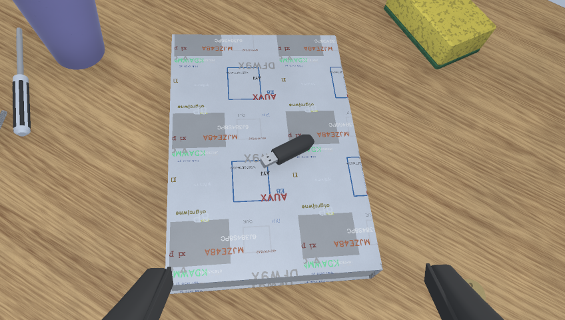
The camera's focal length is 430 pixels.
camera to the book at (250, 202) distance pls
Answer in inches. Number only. 13.2
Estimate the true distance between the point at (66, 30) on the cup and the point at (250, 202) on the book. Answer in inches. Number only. 8.4
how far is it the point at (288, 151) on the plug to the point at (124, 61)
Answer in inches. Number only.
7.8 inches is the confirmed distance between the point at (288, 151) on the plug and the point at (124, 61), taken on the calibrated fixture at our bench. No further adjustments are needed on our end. 7.8
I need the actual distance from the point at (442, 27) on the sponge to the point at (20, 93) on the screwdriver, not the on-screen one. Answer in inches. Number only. 15.9
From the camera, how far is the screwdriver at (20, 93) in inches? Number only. 14.9
